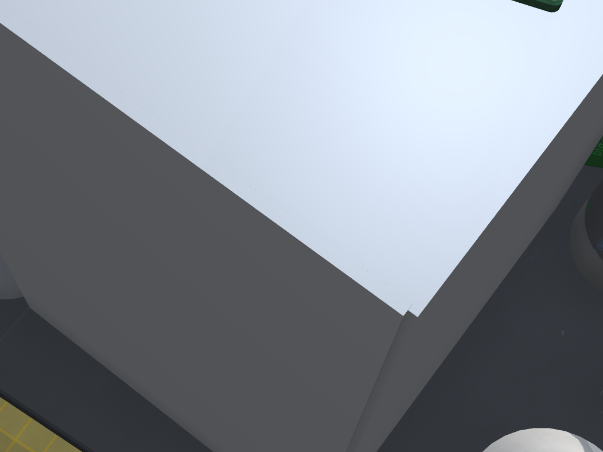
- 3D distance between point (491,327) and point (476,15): 46.4 centimetres.
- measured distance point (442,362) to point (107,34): 48.8 centimetres.
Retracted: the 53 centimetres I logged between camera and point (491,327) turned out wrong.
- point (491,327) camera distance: 80.3 centimetres.
